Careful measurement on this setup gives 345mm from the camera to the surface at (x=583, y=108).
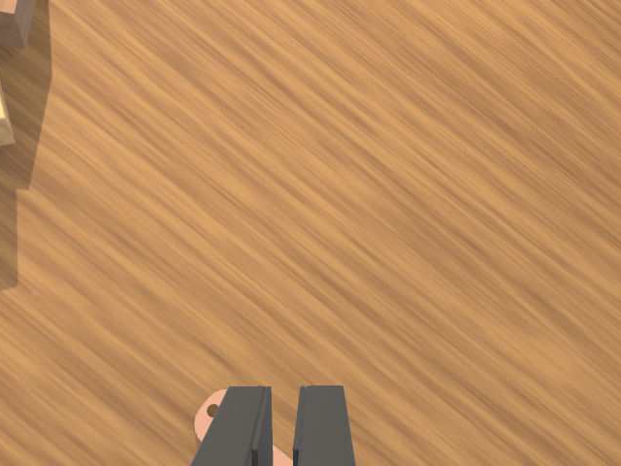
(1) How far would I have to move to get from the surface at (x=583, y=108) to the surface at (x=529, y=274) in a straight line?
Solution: 96mm
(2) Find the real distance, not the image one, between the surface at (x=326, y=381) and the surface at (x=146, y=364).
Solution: 69mm
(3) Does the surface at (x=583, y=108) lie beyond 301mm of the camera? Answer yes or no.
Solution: yes
